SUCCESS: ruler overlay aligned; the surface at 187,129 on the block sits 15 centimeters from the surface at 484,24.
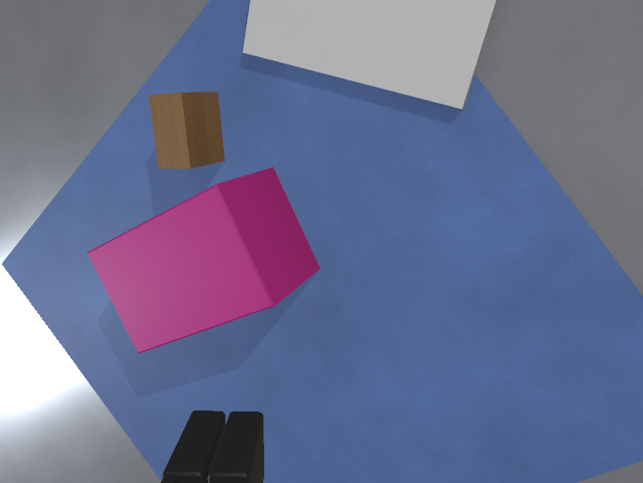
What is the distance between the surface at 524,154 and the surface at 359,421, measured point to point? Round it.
Roughly 18 centimeters.
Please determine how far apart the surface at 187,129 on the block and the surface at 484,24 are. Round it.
15 centimeters.
